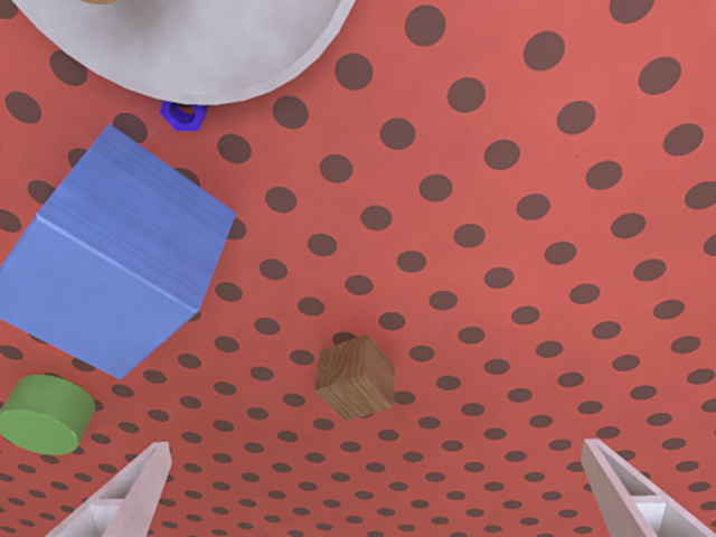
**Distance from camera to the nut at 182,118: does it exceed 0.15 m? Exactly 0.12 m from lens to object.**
no

